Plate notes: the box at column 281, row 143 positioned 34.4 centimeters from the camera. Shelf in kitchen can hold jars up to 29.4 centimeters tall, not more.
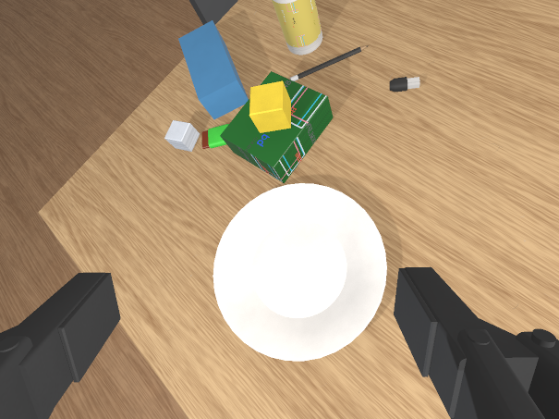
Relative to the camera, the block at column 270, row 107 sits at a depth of 32.2 centimeters.
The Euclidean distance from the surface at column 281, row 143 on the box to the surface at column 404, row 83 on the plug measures 14.3 centimeters.
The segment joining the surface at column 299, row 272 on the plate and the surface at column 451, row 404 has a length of 26.4 centimeters.
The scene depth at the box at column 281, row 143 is 34.4 centimeters.
